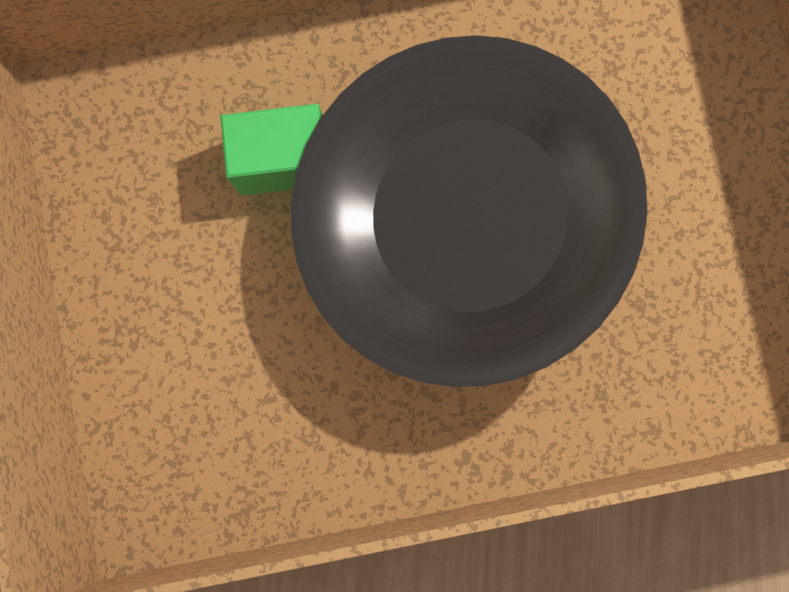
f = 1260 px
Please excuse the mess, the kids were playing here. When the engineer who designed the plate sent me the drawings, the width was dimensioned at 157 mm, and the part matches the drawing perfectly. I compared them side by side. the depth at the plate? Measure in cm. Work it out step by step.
Actual size: about 15.7 cm (given)
Edges: (291, 211), (647, 211)
Size in pixels = 647 - 291 = 356 px
Distance = focal length * actual size / size in pixels = 1260 * 15.7 / 356 = 55.6 cm
